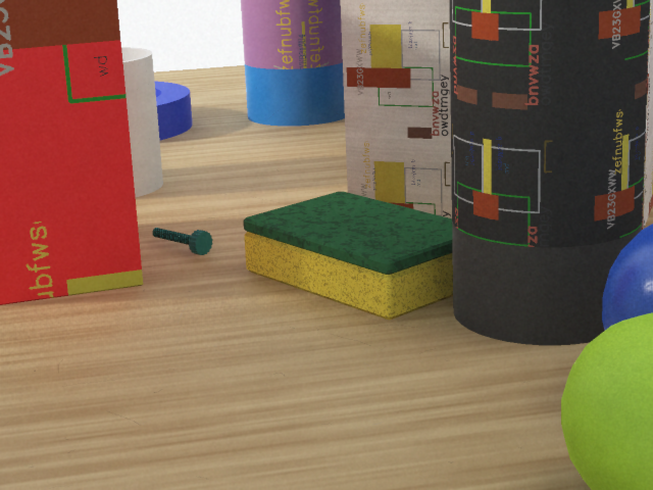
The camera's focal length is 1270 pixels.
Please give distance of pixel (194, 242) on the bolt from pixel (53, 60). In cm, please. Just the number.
11.9
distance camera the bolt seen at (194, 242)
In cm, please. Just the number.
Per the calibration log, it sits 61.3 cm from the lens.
61.3
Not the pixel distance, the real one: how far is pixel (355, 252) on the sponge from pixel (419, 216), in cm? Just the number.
5.6
